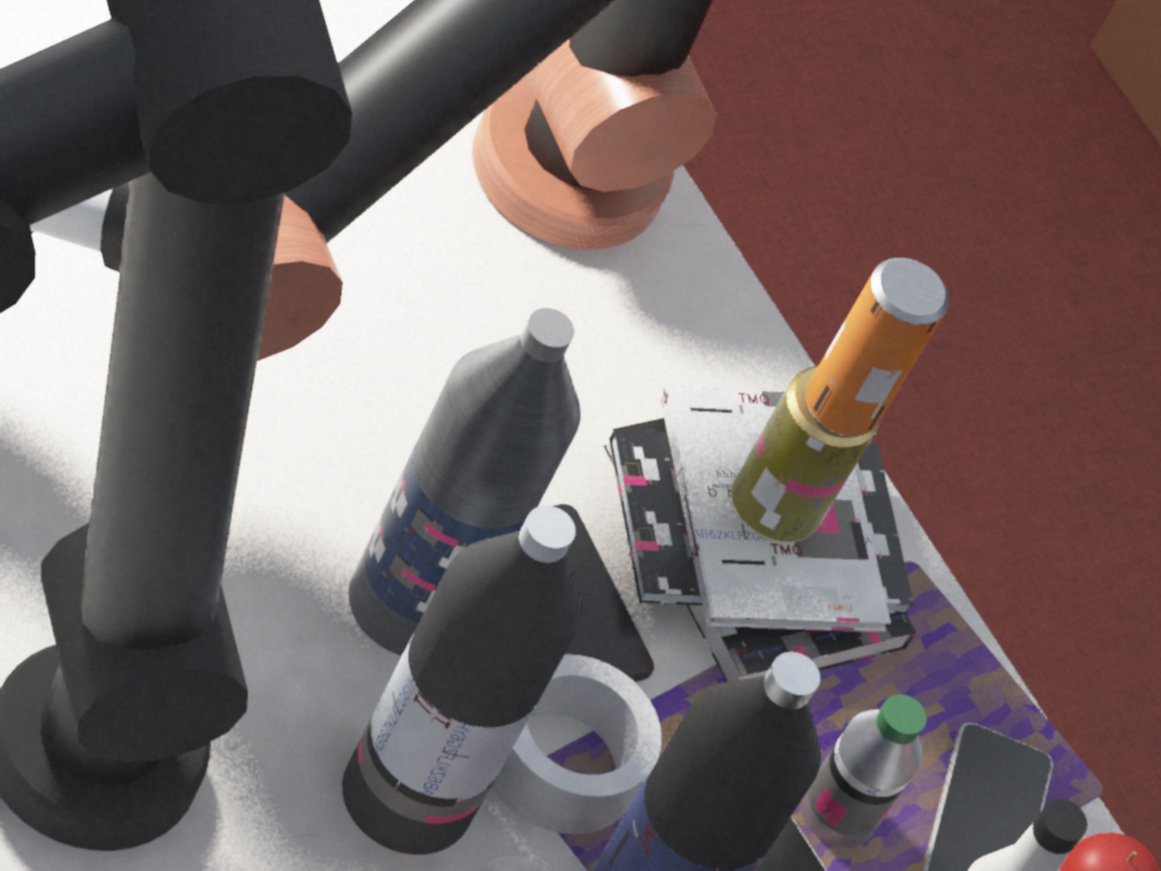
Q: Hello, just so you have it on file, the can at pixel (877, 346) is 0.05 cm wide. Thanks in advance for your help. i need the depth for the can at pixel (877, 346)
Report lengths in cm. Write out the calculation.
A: 0.05 cm can't be right, so I'll go by the picture.
Physical span ≈ 5.2 cm
Edges: (842, 326), (911, 368)
Apparent span = √((911 − 842)² + (368 − 326)²) = 81 px
Focal length ≈ 4720 px
Distance = focal length × physical span ÷ apparent span = 4720 × 5.2 ÷ 81 = 303.0 cm
